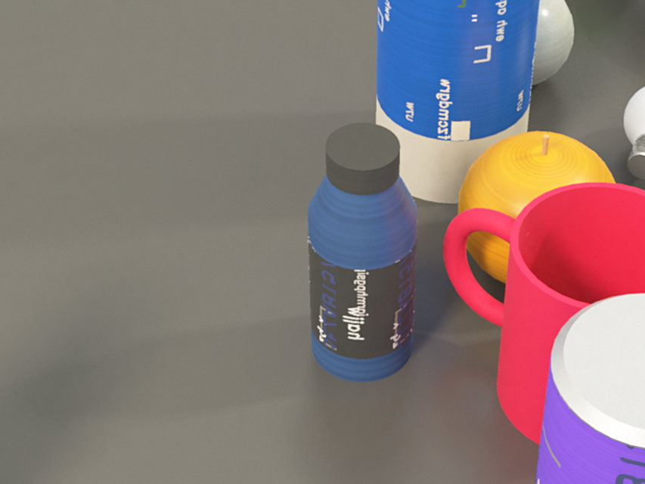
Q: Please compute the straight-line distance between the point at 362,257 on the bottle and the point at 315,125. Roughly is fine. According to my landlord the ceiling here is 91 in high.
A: 8 in.
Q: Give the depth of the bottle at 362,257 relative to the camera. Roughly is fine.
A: 25 in.
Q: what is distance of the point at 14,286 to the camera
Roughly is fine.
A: 29 in.
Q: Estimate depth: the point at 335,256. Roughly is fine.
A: 25 in.
